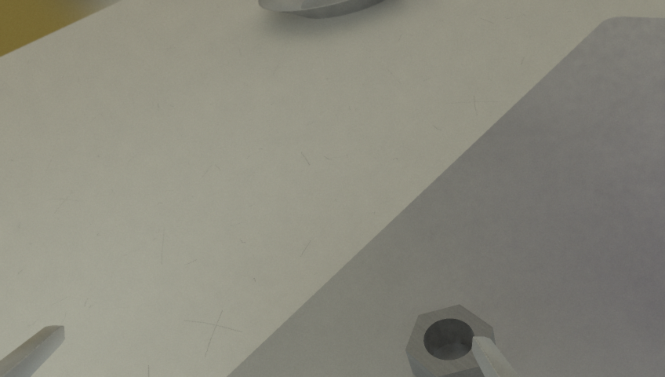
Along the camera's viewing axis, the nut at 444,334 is 188 mm out.
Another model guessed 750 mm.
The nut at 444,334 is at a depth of 188 mm.
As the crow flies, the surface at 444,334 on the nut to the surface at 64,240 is 244 mm.
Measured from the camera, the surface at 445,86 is 349 mm away.
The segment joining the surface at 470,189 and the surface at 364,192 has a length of 55 mm.
